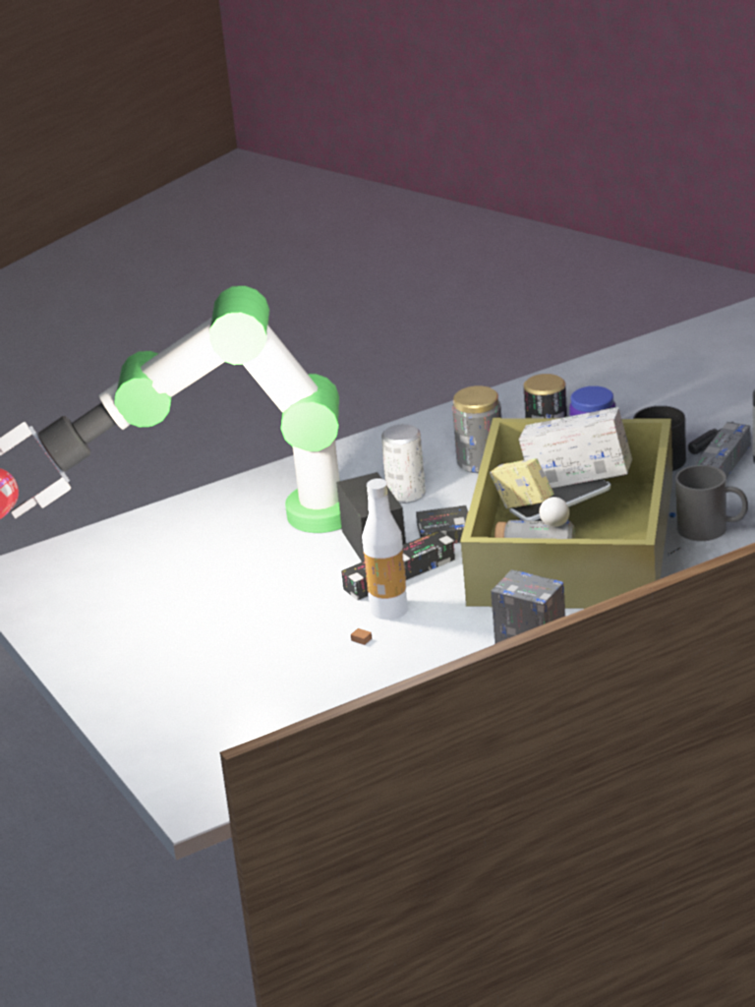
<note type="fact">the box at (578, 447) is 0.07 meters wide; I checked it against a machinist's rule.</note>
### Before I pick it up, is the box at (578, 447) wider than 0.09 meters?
no

